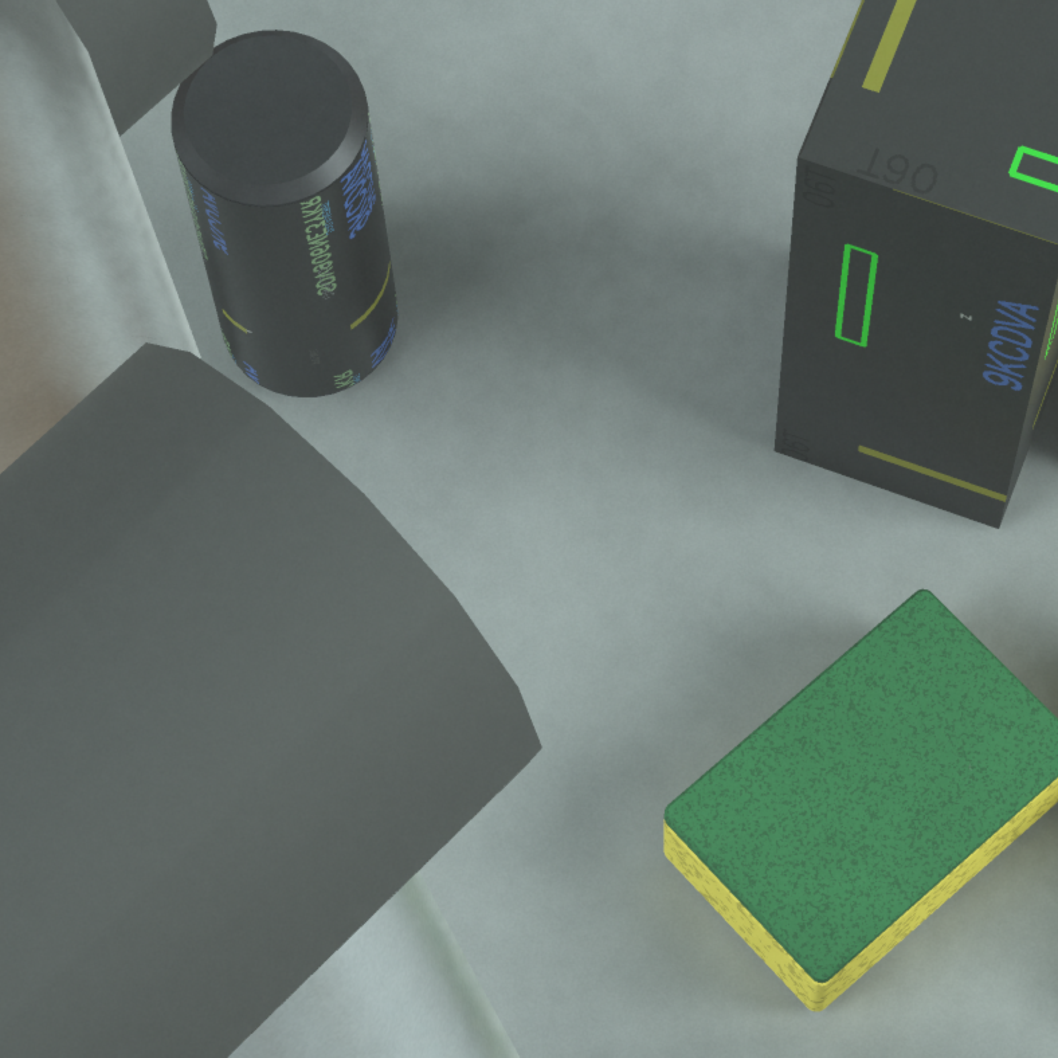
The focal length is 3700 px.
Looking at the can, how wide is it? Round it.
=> Approx. 5cm
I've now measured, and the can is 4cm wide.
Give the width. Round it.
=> 4cm
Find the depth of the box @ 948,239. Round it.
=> Approx. 73cm
